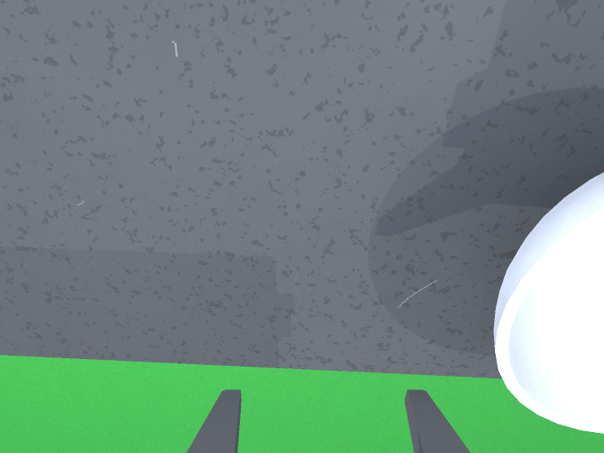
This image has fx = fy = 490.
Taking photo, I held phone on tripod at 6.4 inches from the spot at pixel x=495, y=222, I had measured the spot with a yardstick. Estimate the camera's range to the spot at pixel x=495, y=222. 6.4 inches
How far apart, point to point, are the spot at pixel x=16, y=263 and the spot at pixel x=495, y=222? 6.6 inches
